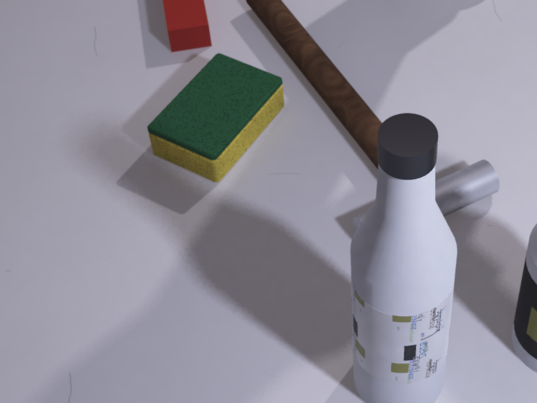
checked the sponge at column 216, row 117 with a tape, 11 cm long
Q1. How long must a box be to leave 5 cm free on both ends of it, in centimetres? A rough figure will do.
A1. That would be 21 cm.

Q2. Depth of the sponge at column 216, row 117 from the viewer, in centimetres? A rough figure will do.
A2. The depth is 88 cm.

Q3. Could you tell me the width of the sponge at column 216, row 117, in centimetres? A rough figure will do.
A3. 8 cm

